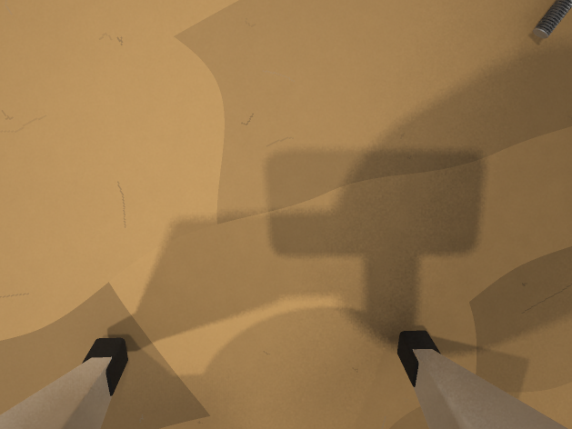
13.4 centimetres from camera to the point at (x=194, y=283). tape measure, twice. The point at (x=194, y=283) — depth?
13.4 centimetres
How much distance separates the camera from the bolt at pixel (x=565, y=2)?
around 10.8 centimetres
